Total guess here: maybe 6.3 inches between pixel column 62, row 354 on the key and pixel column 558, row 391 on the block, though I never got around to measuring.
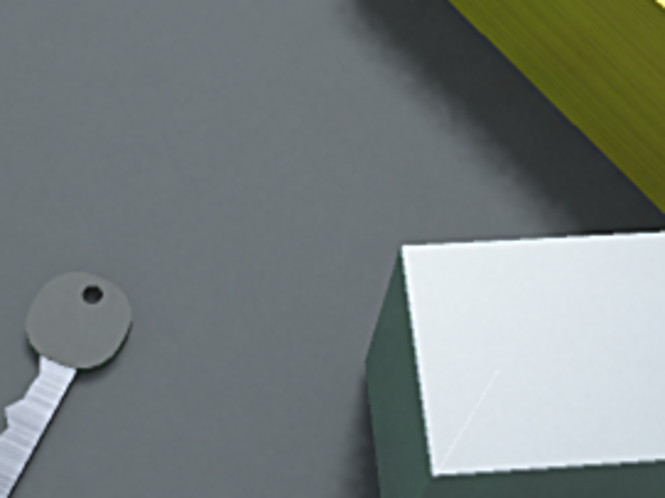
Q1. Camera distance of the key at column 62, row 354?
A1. 10 inches

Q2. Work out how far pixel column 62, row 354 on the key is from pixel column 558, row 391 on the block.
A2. 3.8 inches

